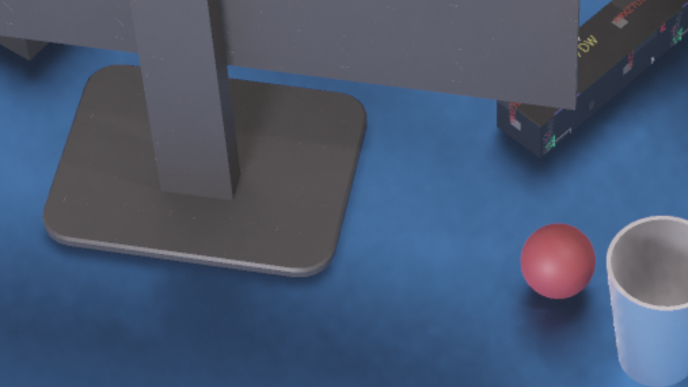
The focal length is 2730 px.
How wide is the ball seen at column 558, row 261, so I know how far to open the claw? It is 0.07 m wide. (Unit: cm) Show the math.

Actual size = 7.0 cm, as given
No estimate is needed, so the answer is 7.0 cm.
